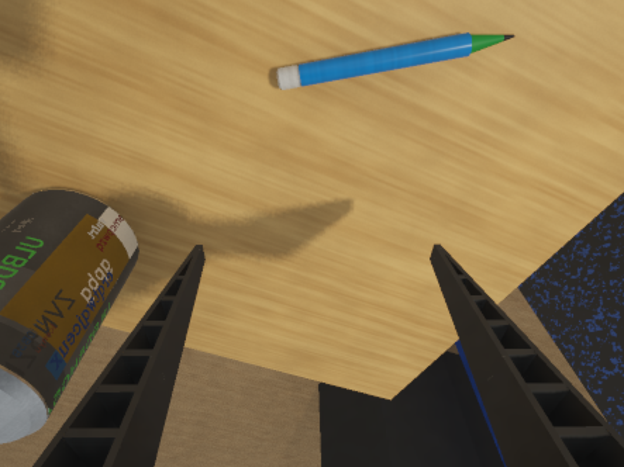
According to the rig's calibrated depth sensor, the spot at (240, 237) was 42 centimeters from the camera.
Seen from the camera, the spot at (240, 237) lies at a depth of 42 centimeters.
